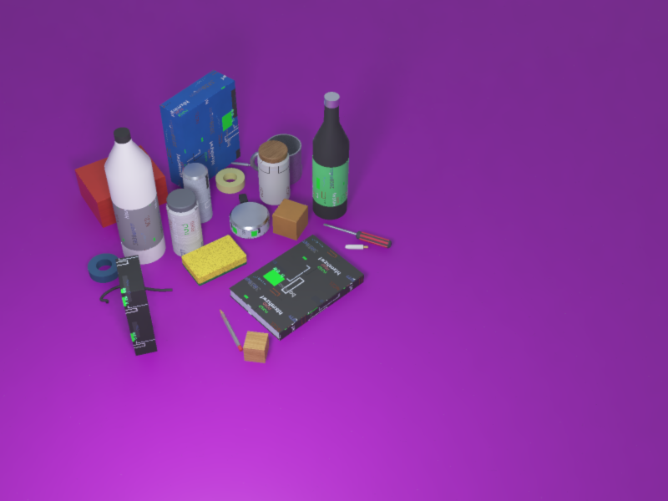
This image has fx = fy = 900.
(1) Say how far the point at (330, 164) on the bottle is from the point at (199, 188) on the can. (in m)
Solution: 0.28
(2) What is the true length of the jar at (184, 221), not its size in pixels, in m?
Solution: 0.14
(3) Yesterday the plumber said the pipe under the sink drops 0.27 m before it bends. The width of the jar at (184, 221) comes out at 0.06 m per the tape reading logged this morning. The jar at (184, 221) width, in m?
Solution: 0.06
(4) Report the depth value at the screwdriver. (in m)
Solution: 1.91
